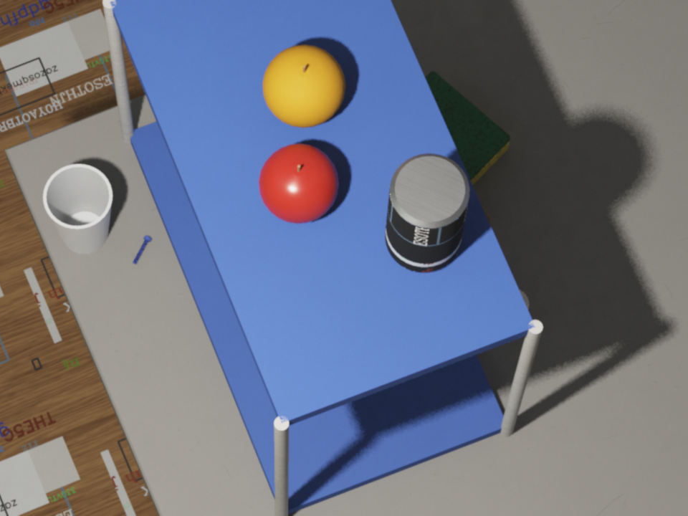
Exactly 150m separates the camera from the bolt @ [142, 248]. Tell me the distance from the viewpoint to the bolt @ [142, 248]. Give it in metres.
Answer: That 150m doesn't fit this picture. I'd estimate 2.77m.
